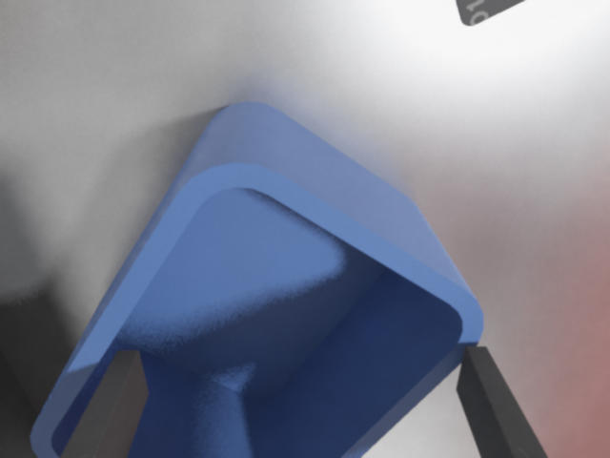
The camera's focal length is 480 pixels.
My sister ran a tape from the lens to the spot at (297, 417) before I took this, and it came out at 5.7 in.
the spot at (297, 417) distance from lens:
5.7 in
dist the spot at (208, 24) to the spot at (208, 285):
2.9 in
